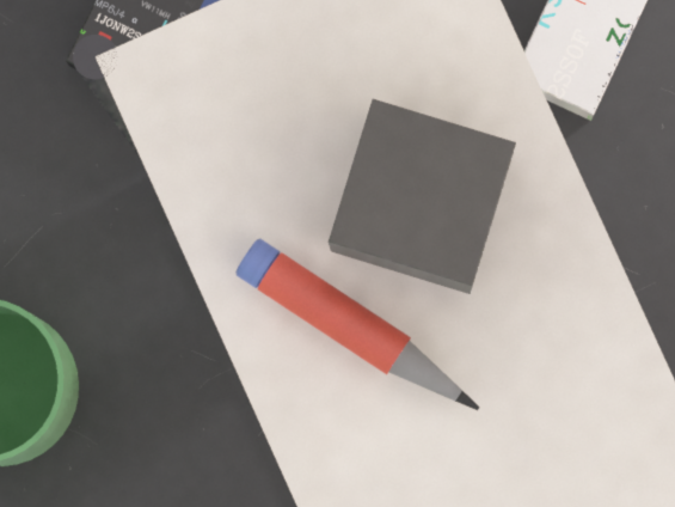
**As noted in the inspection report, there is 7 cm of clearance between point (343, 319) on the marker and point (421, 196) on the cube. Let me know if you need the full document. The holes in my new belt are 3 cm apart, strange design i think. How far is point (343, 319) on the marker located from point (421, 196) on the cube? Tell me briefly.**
7 cm

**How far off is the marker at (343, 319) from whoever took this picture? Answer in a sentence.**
That's 176 cm.

